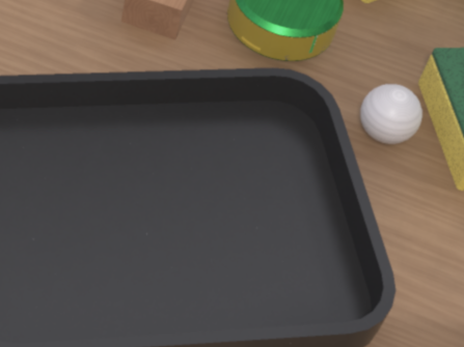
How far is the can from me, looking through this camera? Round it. Approximately 88 cm.
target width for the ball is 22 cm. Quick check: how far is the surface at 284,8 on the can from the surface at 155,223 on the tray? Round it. Straight line: 21 cm.
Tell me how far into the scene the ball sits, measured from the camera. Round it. Roughly 82 cm.
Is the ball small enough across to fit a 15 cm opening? Yes
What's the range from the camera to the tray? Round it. It's 78 cm away.
